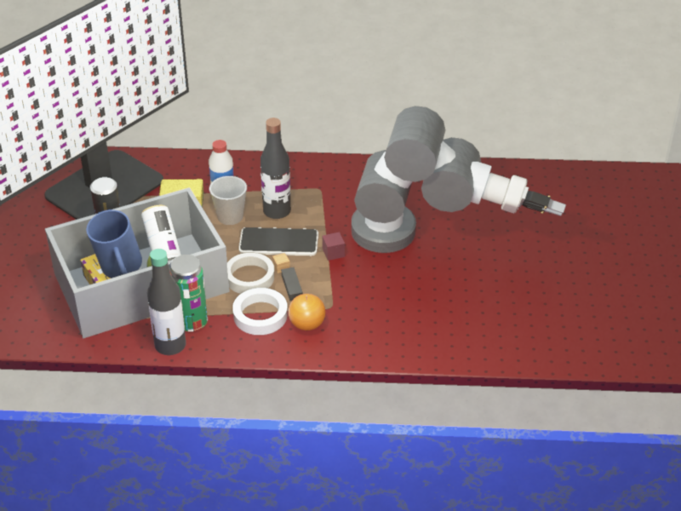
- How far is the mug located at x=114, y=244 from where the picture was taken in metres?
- About 2.33 m.
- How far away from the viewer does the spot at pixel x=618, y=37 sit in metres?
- About 4.71 m.
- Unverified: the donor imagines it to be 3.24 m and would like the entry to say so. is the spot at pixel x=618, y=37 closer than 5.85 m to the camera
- Yes.
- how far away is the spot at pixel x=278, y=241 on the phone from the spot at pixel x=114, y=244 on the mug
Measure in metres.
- About 0.38 m.
